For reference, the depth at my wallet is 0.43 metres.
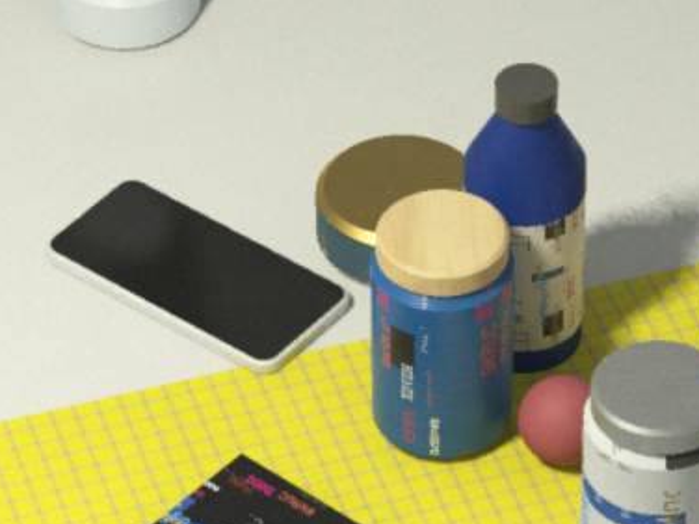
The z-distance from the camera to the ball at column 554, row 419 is 2.36 metres.
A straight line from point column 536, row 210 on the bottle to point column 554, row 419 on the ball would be 0.1 metres long.
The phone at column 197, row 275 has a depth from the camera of 2.48 metres.
